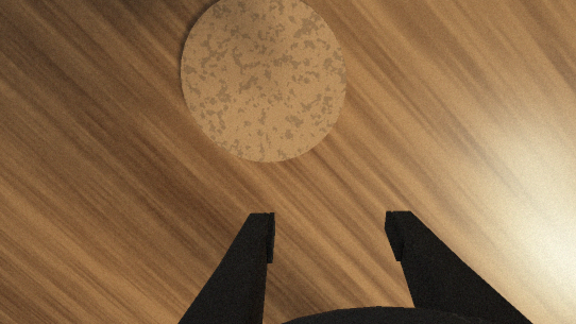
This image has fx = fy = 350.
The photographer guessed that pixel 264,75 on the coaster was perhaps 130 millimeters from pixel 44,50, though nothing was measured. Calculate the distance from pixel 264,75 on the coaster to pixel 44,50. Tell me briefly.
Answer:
Straight line: 132 millimeters.
